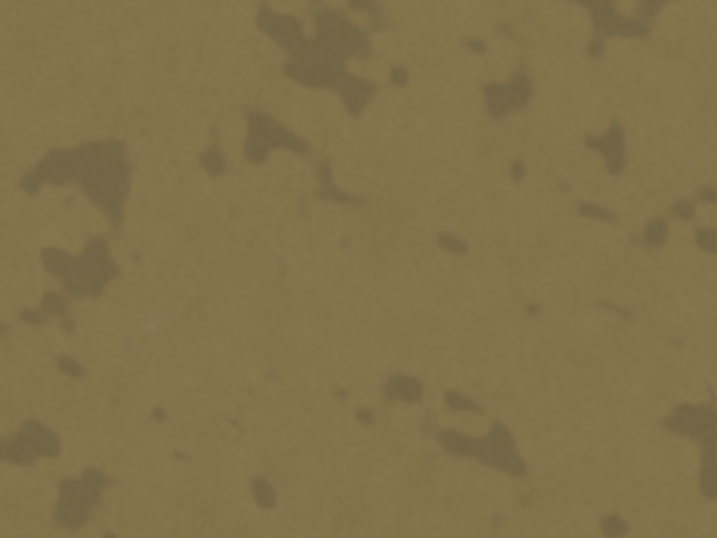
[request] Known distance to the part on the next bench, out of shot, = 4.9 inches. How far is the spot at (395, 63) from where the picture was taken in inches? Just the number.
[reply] 20.9
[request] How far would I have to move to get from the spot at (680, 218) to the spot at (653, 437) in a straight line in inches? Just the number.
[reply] 1
